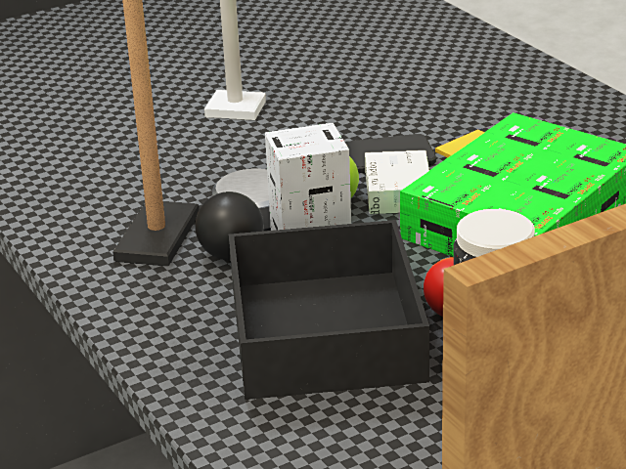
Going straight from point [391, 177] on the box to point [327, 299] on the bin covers 0.21 m.
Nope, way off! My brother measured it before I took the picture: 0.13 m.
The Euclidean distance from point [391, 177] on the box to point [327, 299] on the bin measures 0.13 m.
